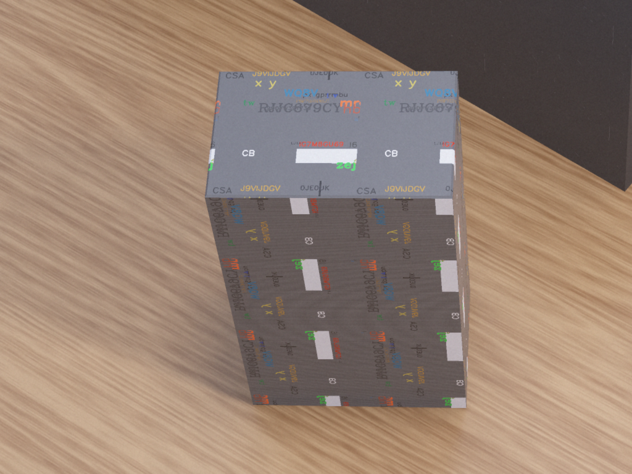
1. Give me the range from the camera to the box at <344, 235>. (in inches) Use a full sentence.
Measured from the camera, the box at <344, 235> is 33.5 in away.
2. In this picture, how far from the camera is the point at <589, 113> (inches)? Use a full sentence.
The point at <589, 113> is at a depth of 39 in.
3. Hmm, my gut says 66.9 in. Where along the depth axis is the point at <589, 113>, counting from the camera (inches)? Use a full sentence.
In camera coordinates, the point at <589, 113> has a depth of 39 in.
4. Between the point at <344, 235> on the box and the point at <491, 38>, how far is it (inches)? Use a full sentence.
The direct distance between the point at <344, 235> on the box and the point at <491, 38> works out to 7.4 in.
